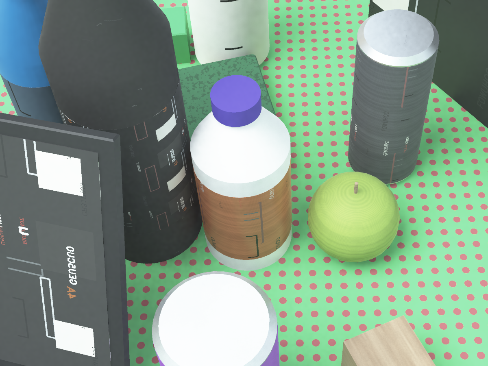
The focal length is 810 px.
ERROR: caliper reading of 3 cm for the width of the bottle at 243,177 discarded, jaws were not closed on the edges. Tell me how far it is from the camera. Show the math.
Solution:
Actual size ≈ 6.2 cm
Endpoints: (194, 174), (291, 171)
Apparent size = √((291 - 194)² + (174 - 171)²) = 97 px
Depth = focal length × actual size / apparent size = 810 × 6.2 / 97 = 51.8 cm
